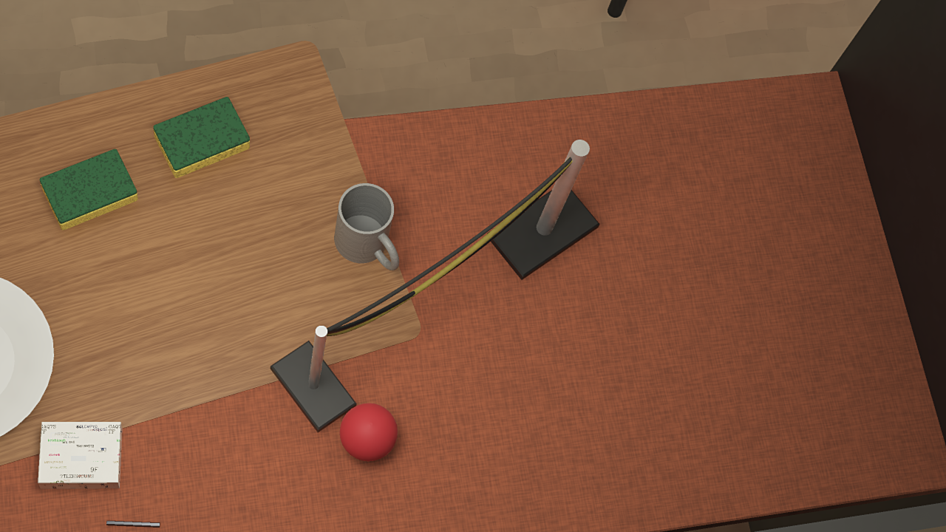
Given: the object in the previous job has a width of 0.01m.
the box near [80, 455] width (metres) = 0.1
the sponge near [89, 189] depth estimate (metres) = 1.9
